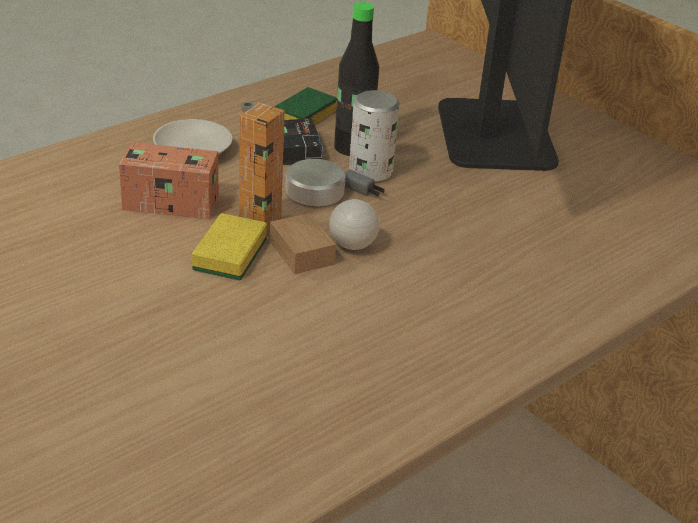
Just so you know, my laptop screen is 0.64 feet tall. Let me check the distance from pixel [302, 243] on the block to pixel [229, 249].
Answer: approx. 0.3 feet
